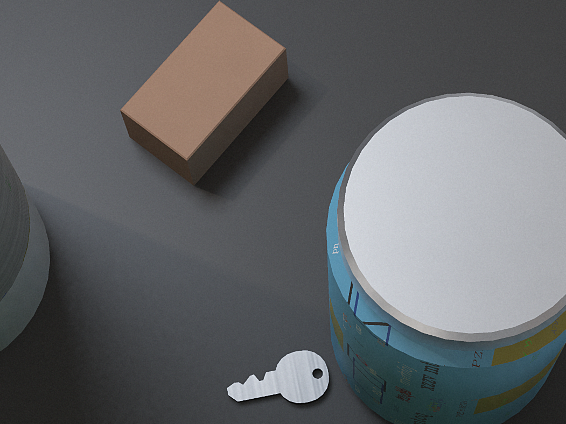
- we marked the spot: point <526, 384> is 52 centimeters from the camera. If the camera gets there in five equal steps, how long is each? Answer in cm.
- 10.4 centimeters
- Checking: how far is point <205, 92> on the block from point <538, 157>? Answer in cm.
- 17 centimeters
